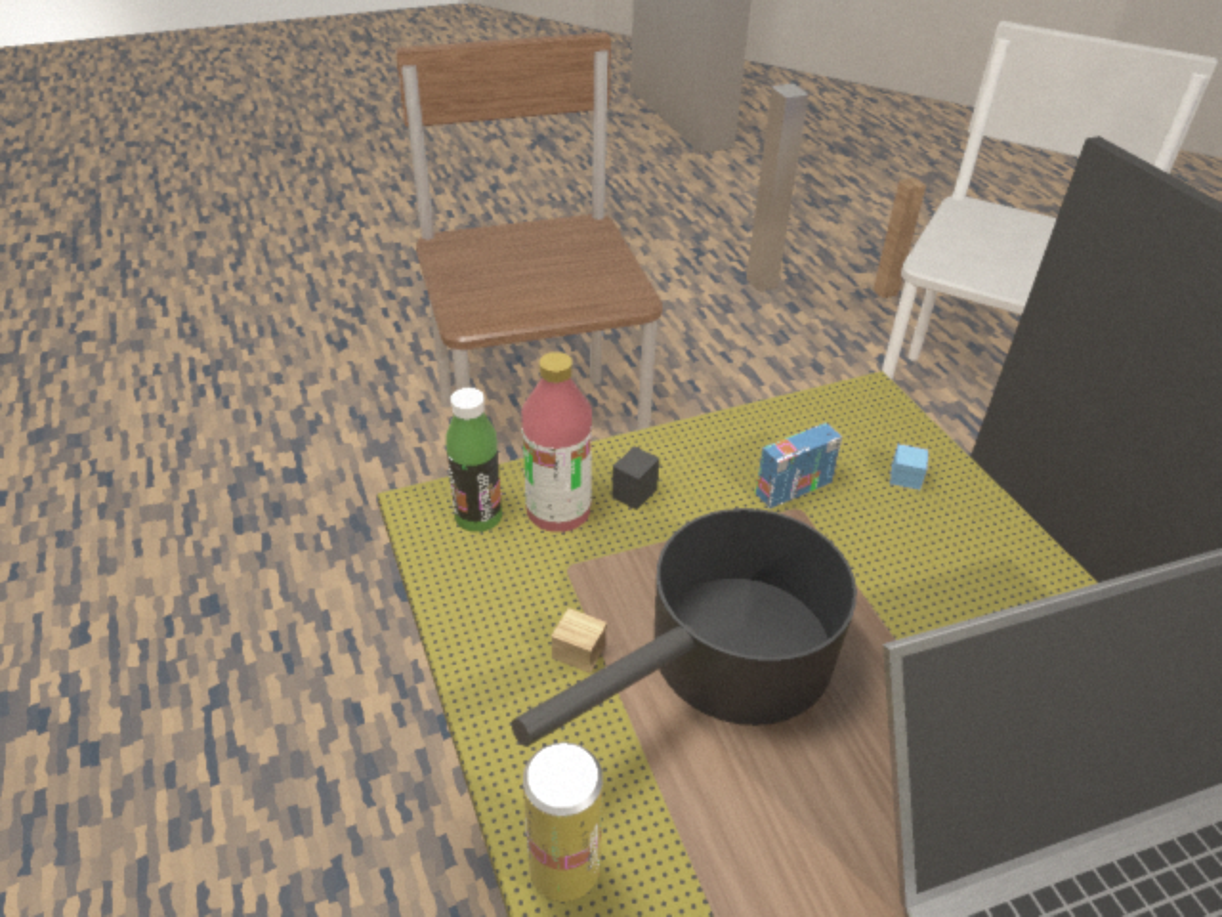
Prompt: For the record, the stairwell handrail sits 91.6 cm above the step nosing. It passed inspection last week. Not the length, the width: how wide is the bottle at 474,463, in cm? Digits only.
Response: 4.6

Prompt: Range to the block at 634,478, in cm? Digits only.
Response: 98.3

